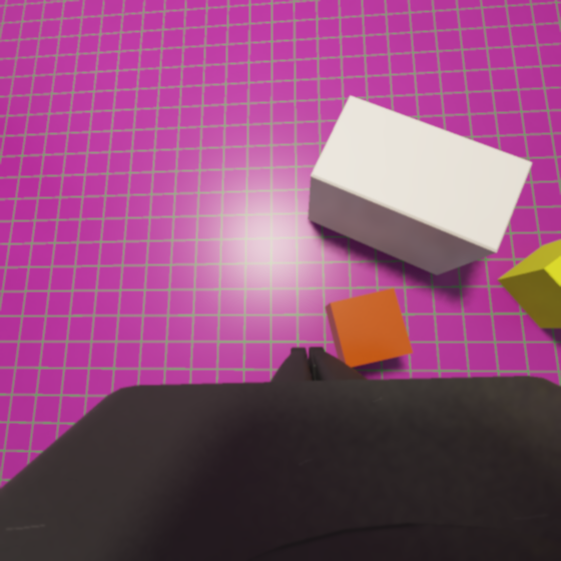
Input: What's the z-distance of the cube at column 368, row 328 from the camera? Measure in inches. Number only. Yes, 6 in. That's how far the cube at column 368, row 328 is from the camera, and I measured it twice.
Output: 6
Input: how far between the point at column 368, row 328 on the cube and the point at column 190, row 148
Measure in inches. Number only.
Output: 7
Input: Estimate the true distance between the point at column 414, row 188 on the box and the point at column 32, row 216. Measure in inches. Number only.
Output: 10
